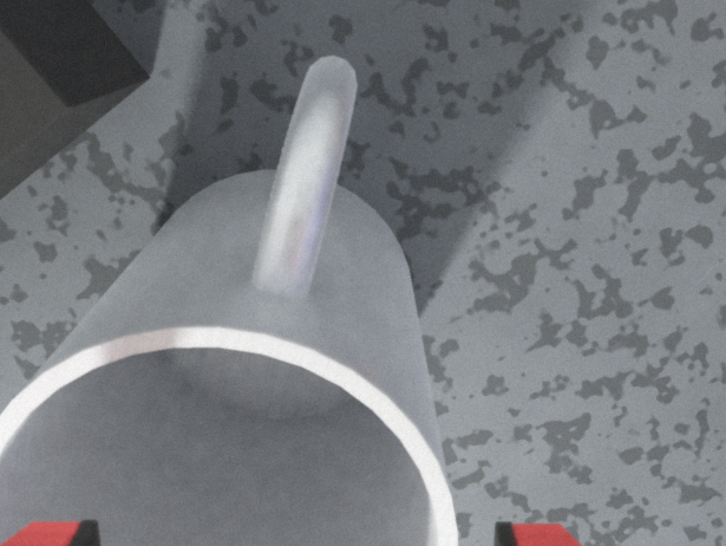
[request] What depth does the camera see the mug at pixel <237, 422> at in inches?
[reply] 9.4 in
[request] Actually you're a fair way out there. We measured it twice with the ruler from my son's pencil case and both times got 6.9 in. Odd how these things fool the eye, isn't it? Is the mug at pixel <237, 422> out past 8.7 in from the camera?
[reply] No
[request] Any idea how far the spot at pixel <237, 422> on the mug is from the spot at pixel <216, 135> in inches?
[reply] 2.4 in
